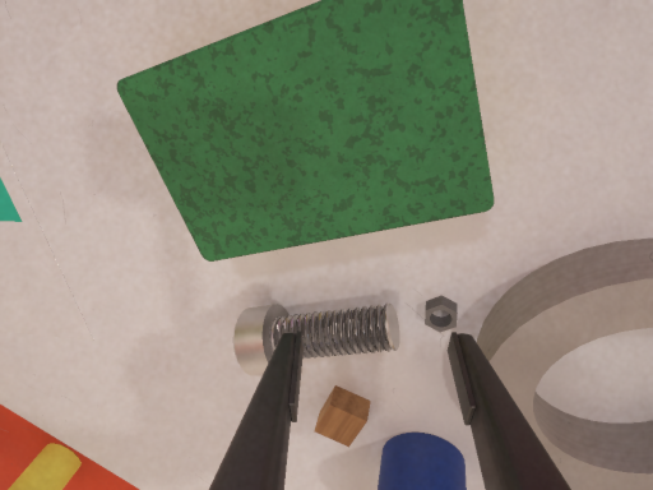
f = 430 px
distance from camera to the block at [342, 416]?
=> 21.4 centimeters.
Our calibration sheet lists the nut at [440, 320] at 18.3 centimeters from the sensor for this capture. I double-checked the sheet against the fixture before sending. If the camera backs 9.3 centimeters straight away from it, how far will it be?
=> 27.6 centimeters.
